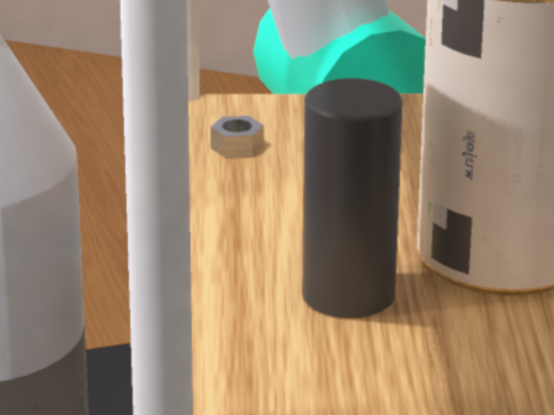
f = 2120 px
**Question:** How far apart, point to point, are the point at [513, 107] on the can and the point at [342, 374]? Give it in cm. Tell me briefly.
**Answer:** Estimated: 11.1 centimeters.

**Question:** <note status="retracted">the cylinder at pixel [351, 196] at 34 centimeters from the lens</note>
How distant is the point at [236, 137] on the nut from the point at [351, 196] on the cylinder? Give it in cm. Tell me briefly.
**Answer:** Roughly 14.4 centimeters in a straight line.

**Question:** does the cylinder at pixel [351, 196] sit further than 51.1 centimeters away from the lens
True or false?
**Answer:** true

